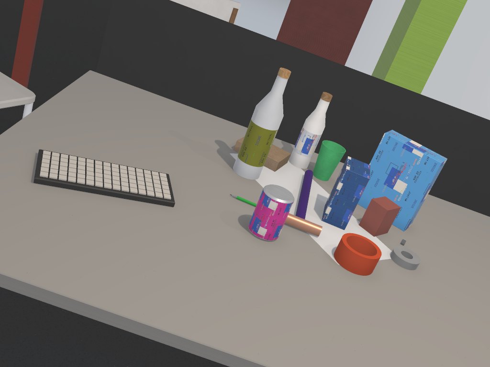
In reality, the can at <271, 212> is 0.07 m wide.
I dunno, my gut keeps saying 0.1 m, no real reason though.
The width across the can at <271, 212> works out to 0.07 m.
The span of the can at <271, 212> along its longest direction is 0.12 m.
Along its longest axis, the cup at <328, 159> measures 0.12 m.
